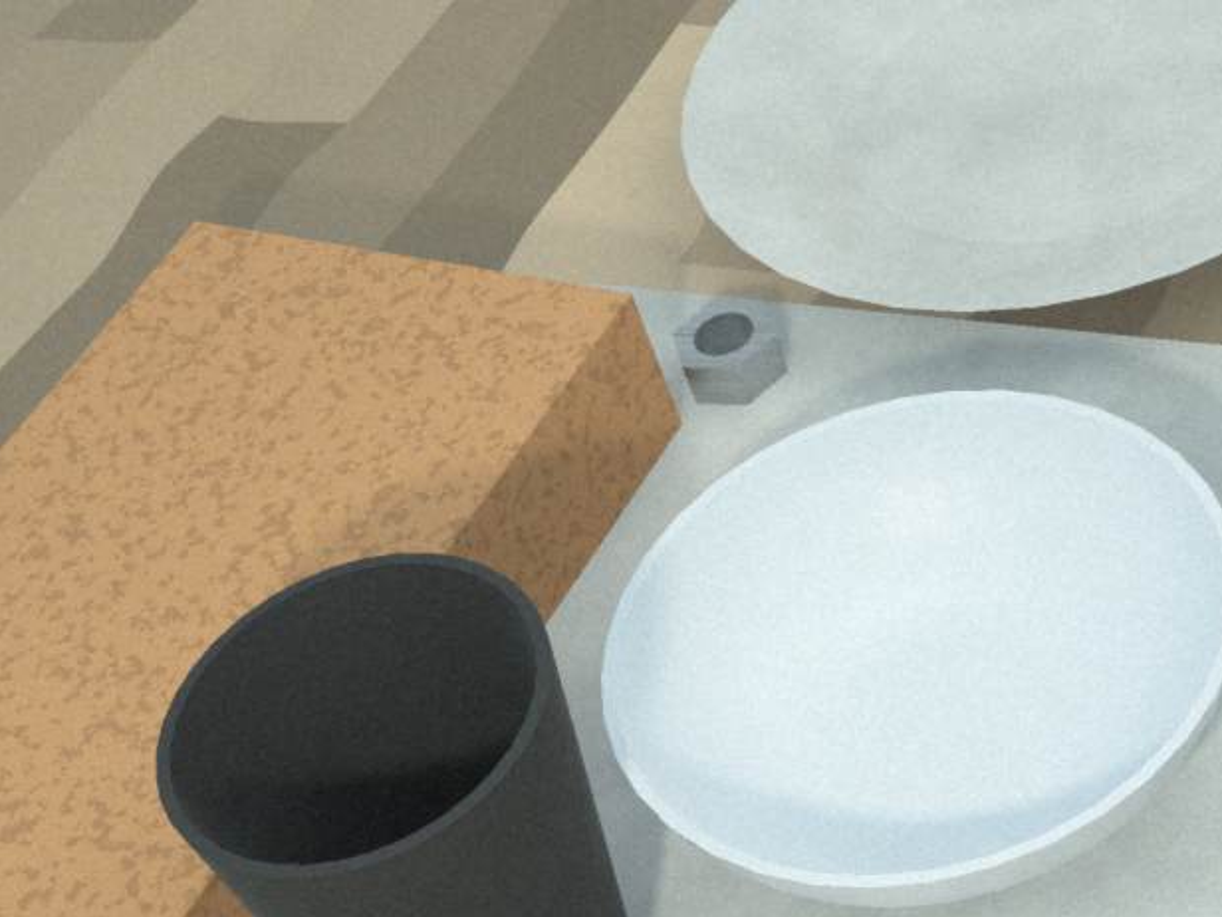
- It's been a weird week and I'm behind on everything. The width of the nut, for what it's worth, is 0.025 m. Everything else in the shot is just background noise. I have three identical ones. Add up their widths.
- That would be 0.075 m.
